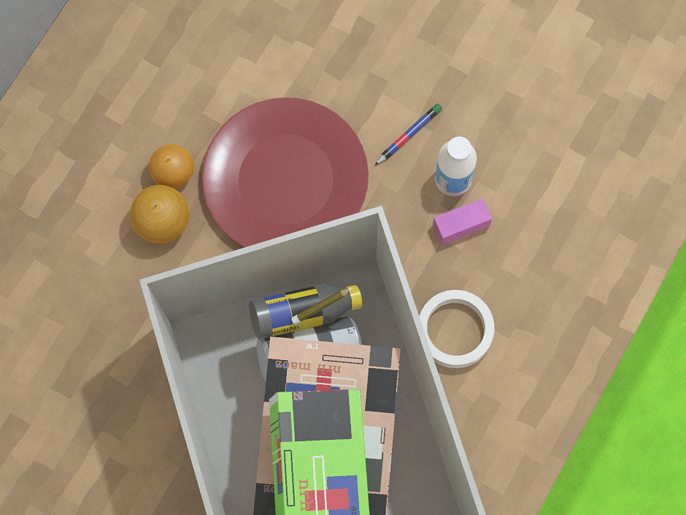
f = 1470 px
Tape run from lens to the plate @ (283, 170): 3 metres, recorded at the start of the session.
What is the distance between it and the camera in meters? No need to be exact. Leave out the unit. 3
